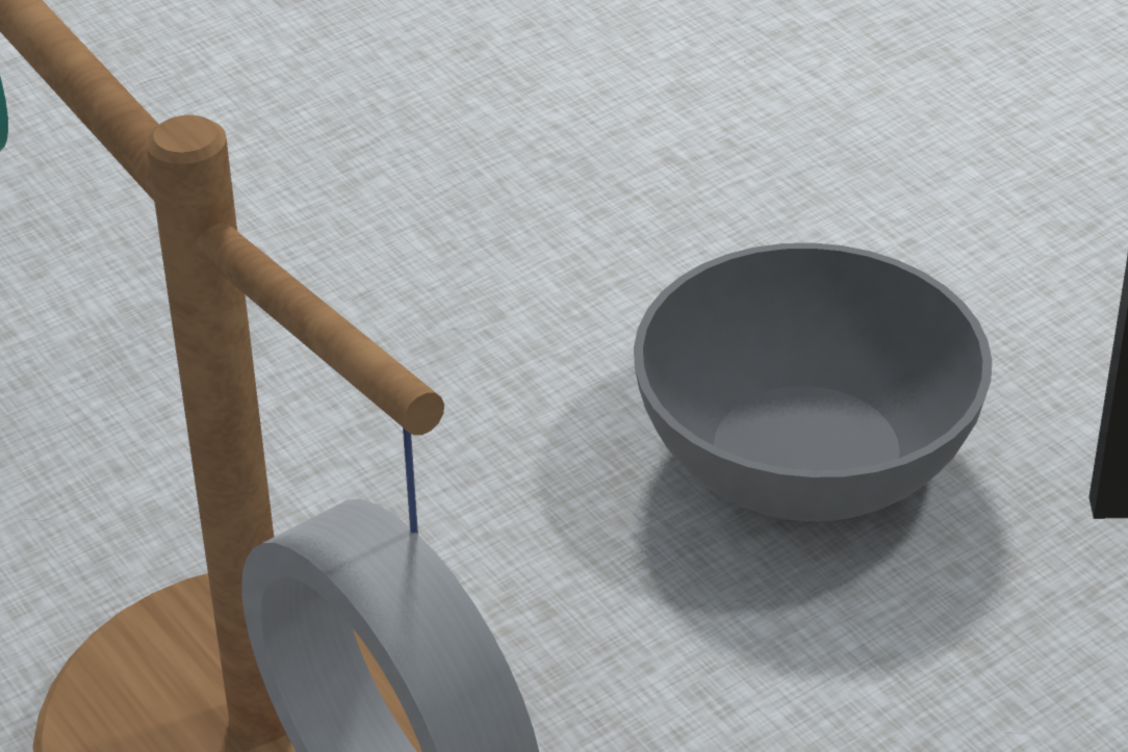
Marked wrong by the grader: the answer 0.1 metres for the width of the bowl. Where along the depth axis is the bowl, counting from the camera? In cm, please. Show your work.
Real span ~ 11.1 cm
Edge pixels: (639, 388), (990, 375)
Span in the image = sqrt((990 - 639)**2 + (388 - 375)**2) = 351 px
Focal length ~ 2640 px
Distance from the camera = focal length * real span / span in the image = 2640 * 11.1 / 351 = 83.5 cm
